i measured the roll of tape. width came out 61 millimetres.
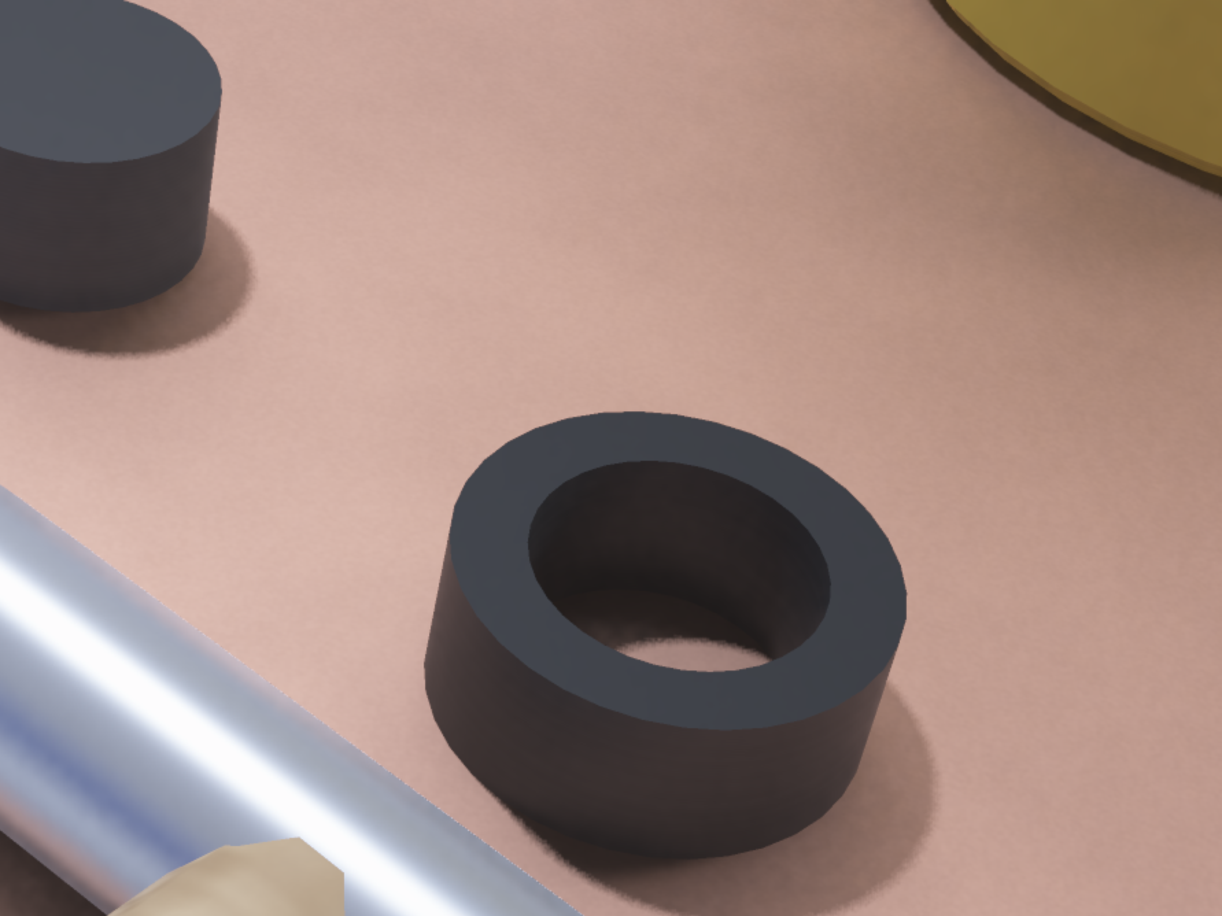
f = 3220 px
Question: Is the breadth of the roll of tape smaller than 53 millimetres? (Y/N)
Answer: N

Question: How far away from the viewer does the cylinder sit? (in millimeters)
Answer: 474

